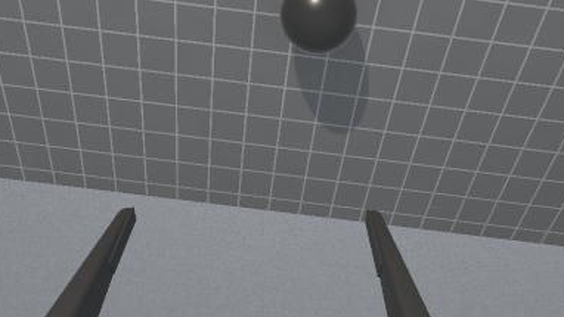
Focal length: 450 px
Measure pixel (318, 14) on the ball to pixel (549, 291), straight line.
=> About 2 m.
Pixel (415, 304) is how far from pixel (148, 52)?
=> About 0.325 m.
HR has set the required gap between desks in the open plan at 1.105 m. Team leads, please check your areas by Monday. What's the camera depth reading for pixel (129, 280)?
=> About 1.976 m.
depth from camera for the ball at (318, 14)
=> About 0.296 m.
